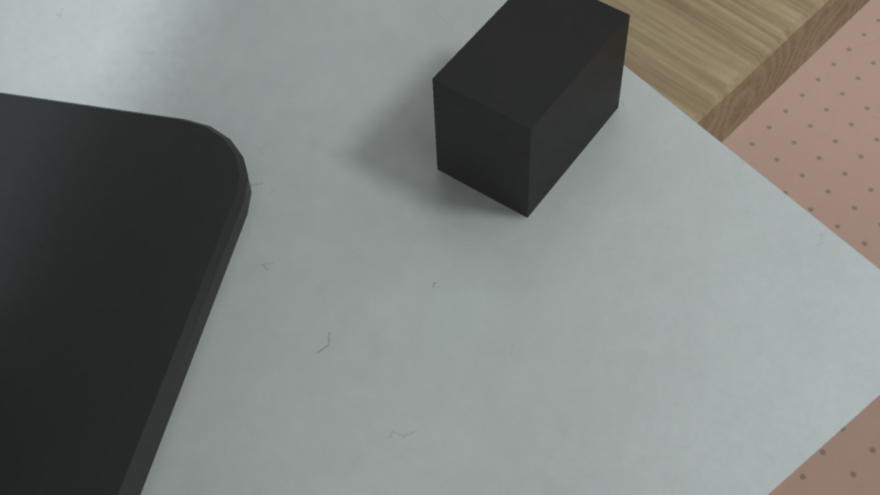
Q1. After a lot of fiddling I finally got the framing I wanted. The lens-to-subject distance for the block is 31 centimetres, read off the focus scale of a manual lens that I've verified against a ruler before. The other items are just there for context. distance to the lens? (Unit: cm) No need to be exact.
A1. 31

